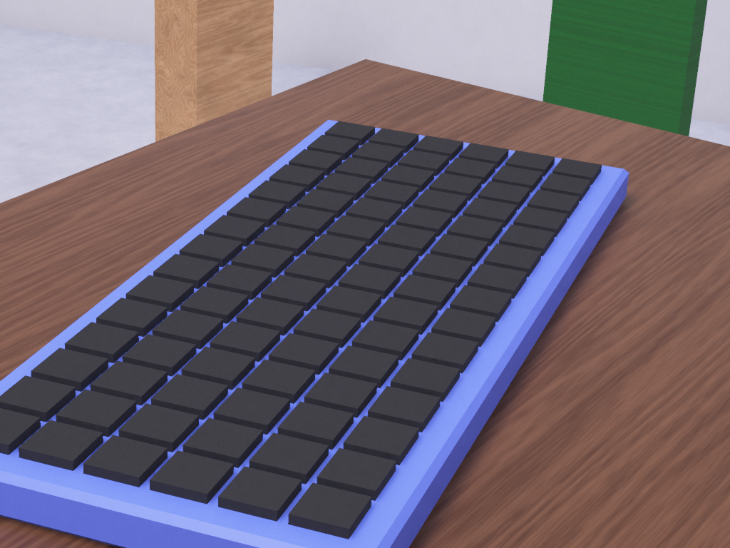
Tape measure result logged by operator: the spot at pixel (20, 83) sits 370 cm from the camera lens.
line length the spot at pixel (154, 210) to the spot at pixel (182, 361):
15.7 cm
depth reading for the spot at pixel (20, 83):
370 cm
